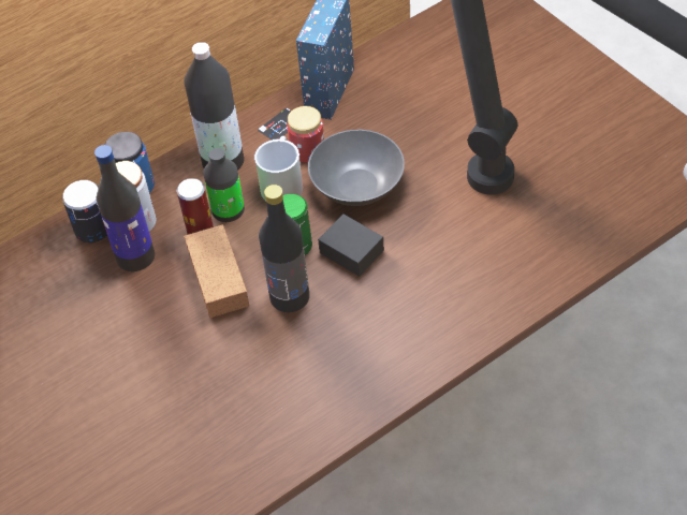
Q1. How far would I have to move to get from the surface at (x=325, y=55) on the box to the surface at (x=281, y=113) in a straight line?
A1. About 0.21m.

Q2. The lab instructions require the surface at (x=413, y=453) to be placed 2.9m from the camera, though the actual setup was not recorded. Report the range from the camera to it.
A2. About 2.96m.

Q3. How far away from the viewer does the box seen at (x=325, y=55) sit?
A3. About 2.48m.

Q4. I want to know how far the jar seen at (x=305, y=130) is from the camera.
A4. About 2.48m.

